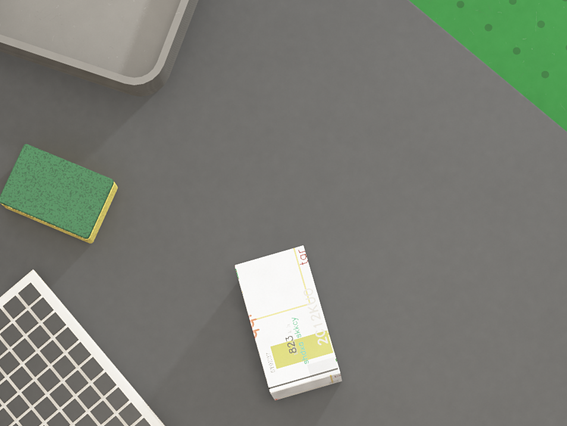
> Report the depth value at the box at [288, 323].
That's 1.51 m.
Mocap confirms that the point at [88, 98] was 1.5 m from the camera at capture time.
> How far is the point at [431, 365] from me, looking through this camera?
Depth: 1.43 m.
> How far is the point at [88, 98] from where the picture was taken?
1.5 m, going by the figure you gave.
